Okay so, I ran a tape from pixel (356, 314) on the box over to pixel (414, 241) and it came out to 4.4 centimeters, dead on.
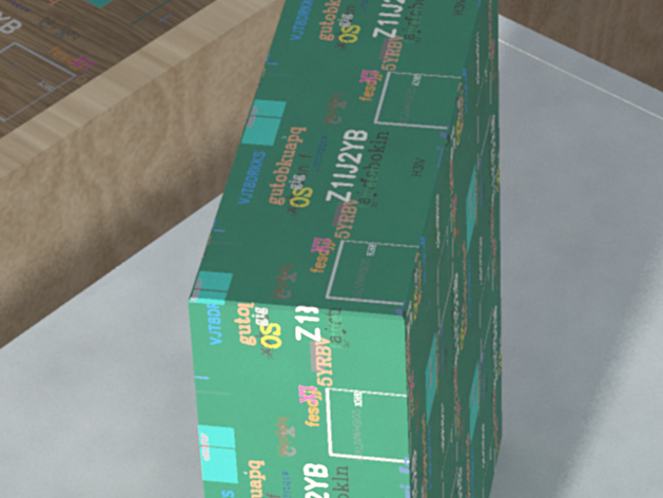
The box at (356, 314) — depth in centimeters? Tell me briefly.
120.9 centimeters from the camera.
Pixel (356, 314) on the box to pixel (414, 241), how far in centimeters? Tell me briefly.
I get 4.4 centimeters.
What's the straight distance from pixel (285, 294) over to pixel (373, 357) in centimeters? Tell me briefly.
I get 3.8 centimeters.
